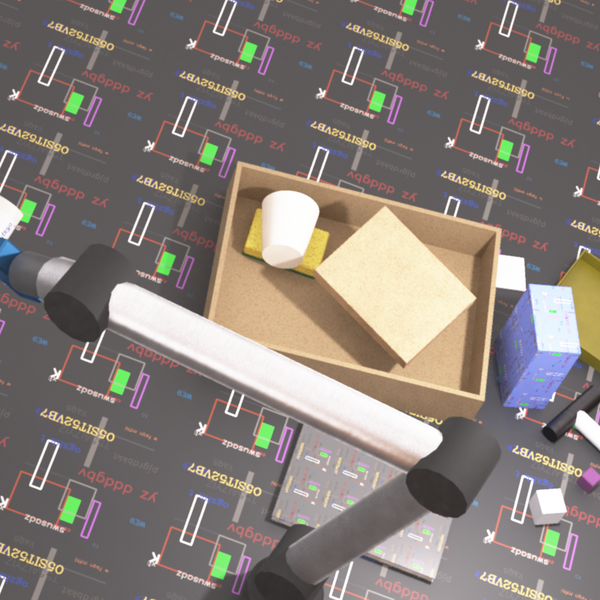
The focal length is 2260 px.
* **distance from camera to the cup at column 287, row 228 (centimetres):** 322
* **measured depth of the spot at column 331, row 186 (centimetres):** 328
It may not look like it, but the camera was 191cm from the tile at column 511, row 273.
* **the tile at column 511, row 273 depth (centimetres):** 191
